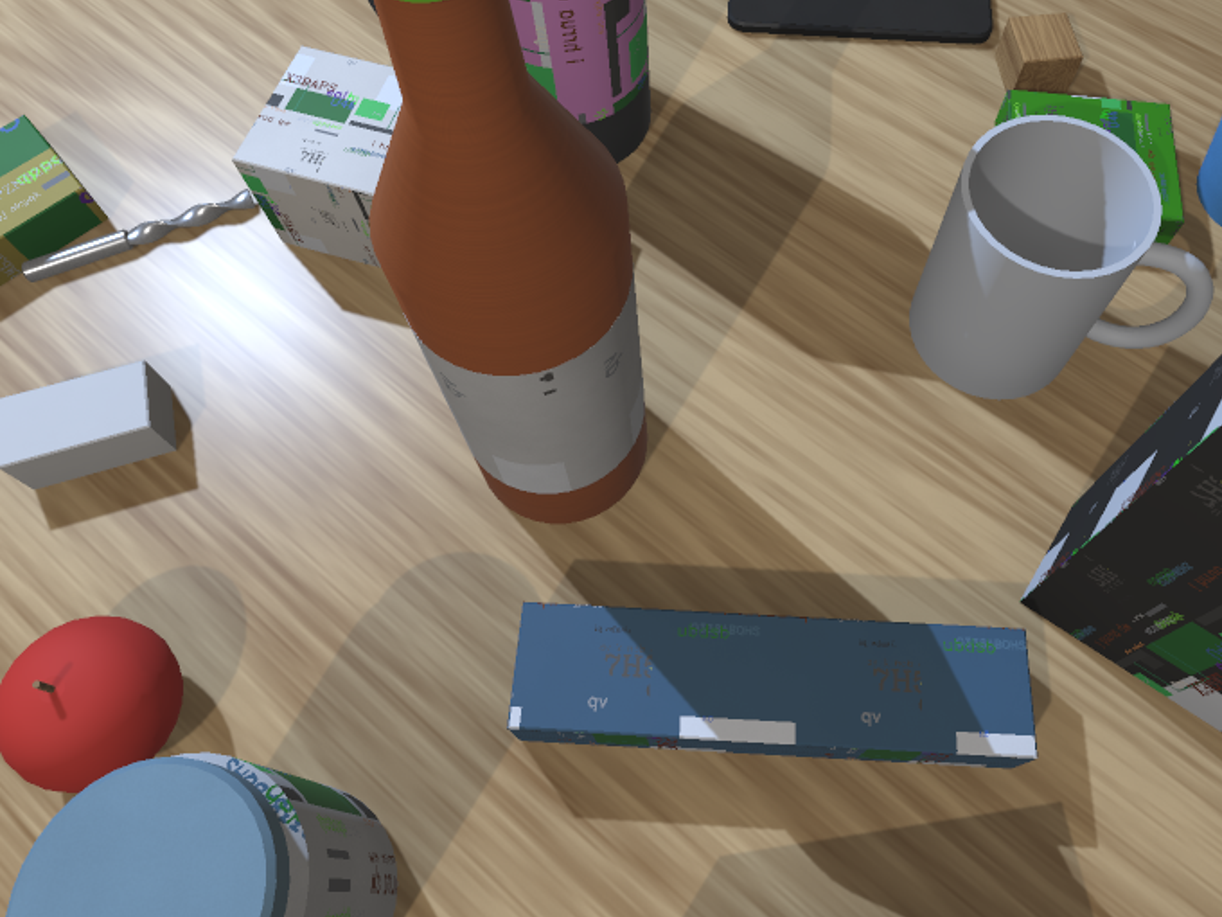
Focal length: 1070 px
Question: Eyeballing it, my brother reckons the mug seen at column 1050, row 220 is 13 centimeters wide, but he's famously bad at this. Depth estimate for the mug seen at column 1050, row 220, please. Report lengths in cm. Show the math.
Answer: Physical size ≈ 11.2 cm
Endpoints: (914, 297), (1159, 204)
Size in the image = √((1159 - 914)² + (297 - 204)²) = 262 px
Depth = focal length × physical size / size in the image = 1070 × 11.2 / 262 = 45.7 cm
